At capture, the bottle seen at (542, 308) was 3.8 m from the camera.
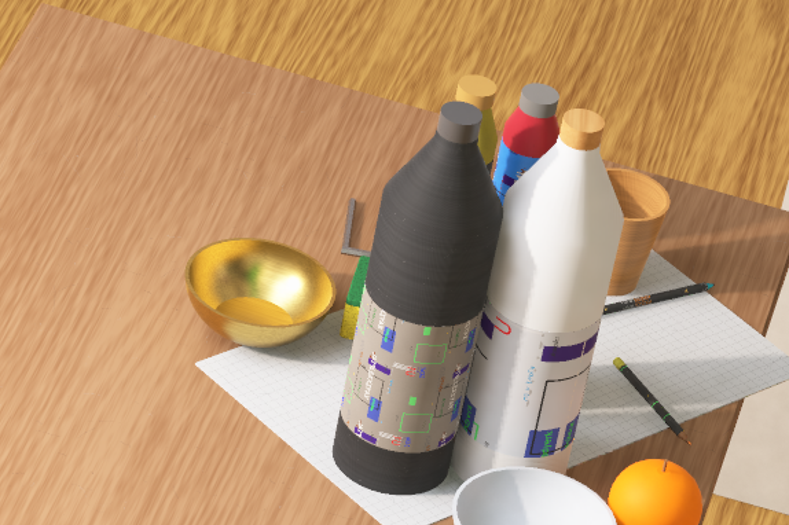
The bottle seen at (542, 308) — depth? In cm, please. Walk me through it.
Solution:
Depth: about 380.0 cm (from the question)
No estimate is needed, so the answer is 380.0 cm.
